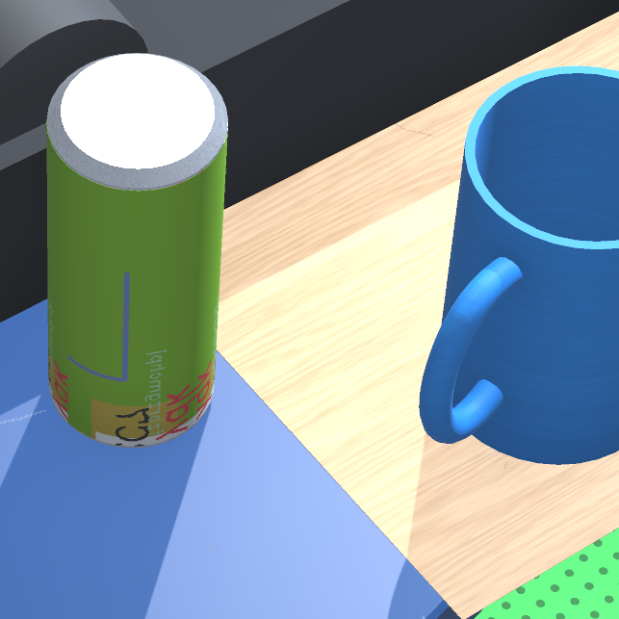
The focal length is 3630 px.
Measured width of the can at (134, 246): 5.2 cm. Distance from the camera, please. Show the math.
Actual size ~ 5.2 cm (as stated)
Endpoints: (47, 250), (220, 250)
Size in pixels = 220 - 47 = 173 px
Distance = focal length * actual size / size in pixels = 3630 * 5.2 / 173 = 109.1 cm
